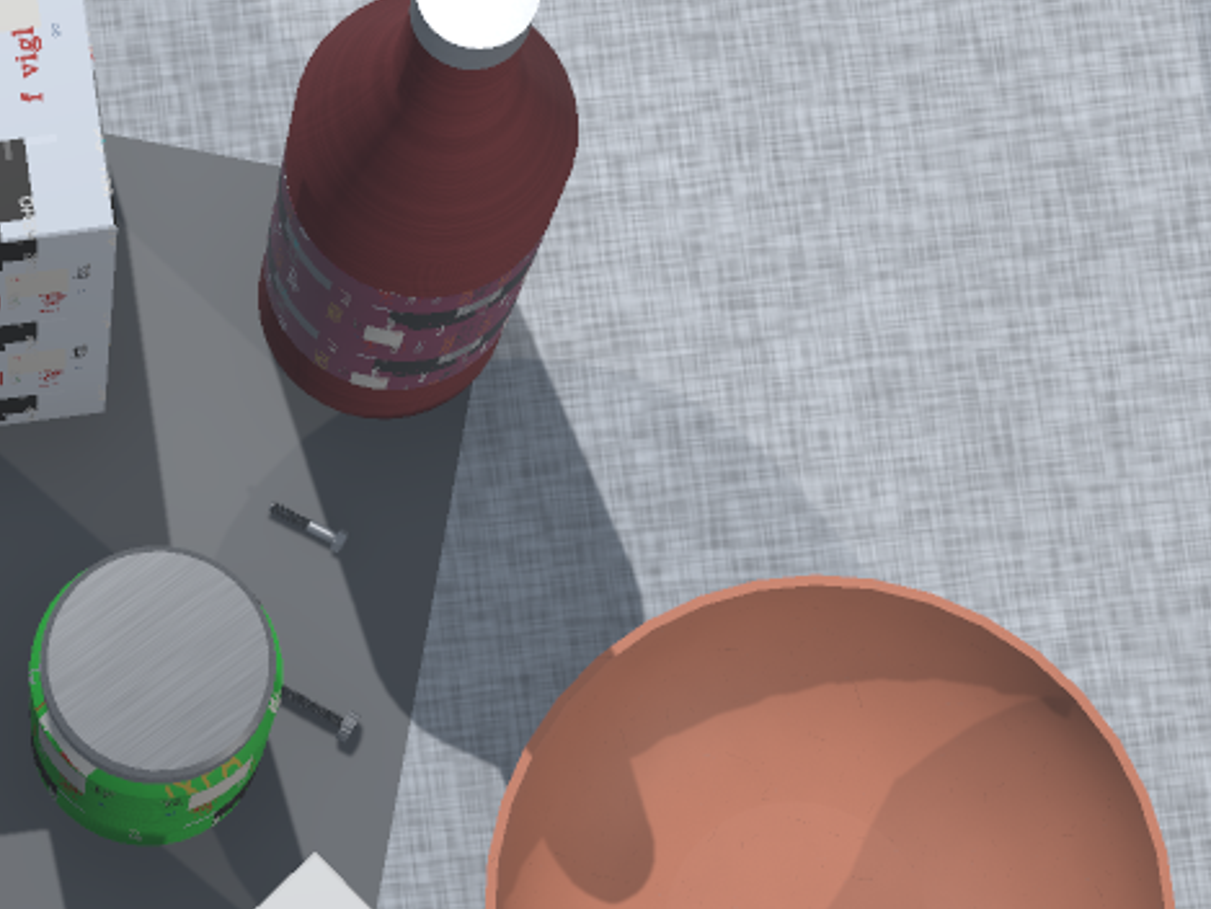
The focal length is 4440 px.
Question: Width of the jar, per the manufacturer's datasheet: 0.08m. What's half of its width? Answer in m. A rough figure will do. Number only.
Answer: 0.04

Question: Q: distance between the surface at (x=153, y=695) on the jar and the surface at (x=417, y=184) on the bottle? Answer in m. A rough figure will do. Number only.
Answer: 0.19

